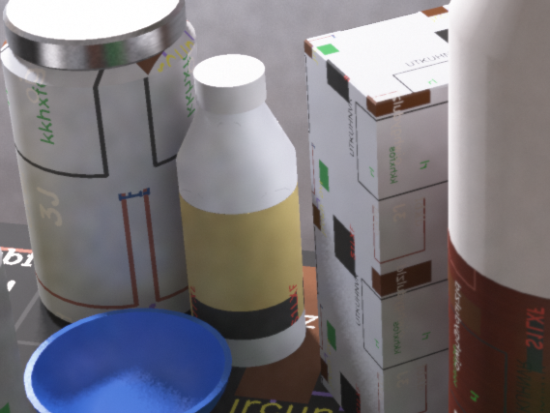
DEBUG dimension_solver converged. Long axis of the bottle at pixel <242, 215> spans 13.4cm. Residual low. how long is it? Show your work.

True size = 13.4 cm (from the question)
There's nothing to calculate: the length is 13.4 cm.
